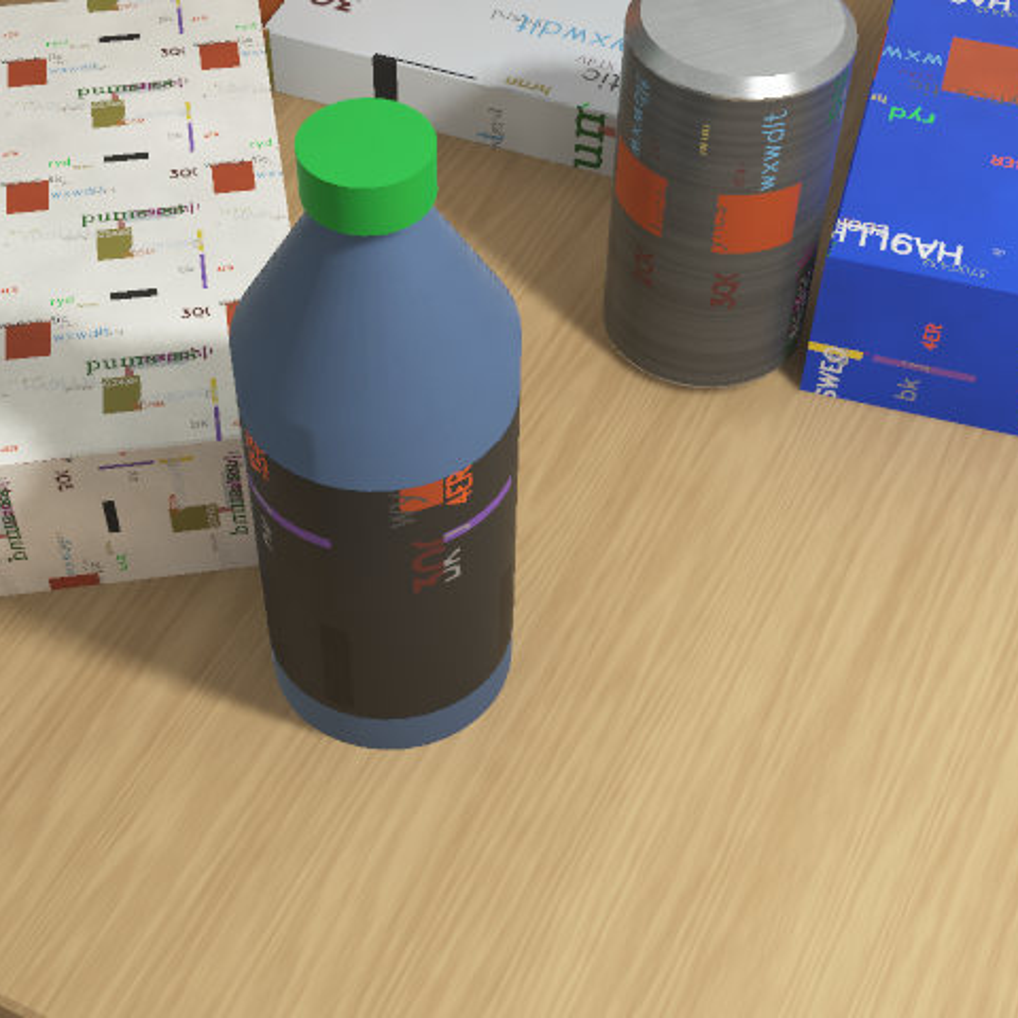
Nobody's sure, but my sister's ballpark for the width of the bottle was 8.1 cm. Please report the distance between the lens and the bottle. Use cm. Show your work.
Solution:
True size ≈ 6.5 cm
Opposite edges: (240, 424), (518, 424)
Size in pixels = 518 − 240 = 278 px
Focal length ≈ 1850 px
Depth = focal length × true size / size in pixels = 1850 × 6.5 / 278 = 43.3 cm
